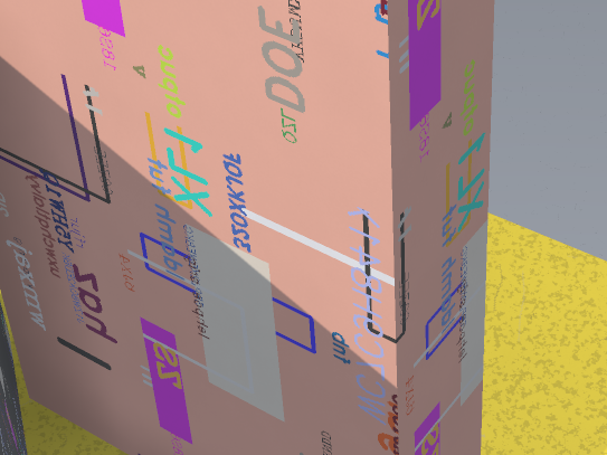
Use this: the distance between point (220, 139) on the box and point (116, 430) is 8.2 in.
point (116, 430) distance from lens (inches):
26.2
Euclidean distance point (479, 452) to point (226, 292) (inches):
5.1
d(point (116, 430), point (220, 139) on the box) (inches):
8.2
